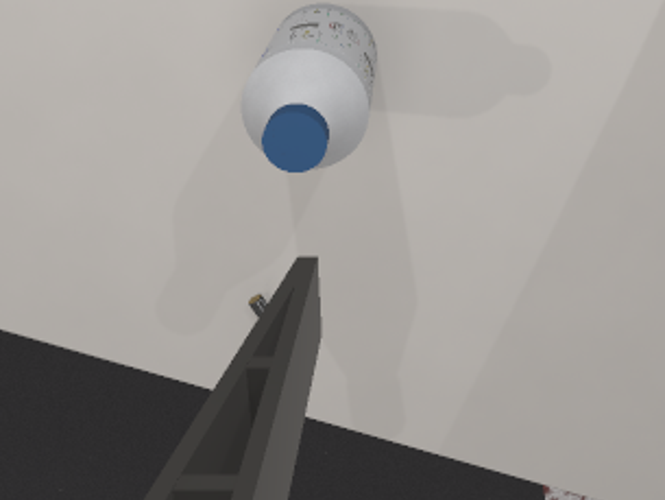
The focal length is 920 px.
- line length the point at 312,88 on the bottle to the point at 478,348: 280 millimetres
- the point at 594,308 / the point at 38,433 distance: 581 millimetres
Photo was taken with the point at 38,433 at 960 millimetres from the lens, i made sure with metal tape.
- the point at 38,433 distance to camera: 960 millimetres
